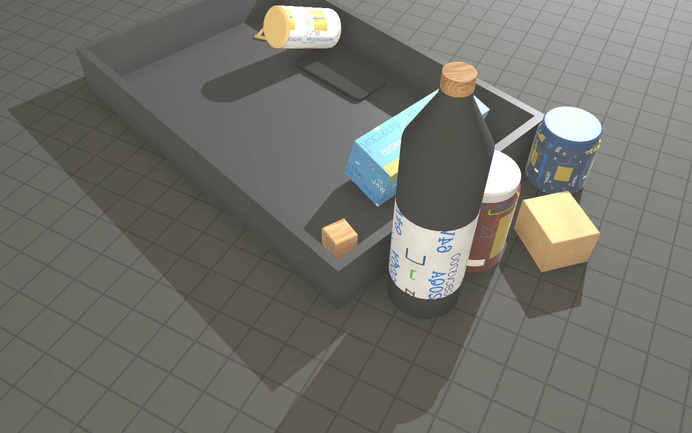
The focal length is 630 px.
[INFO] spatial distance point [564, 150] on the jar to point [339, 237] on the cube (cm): 31.6
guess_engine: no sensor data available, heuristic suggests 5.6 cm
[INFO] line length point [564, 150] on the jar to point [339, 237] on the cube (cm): 31.6
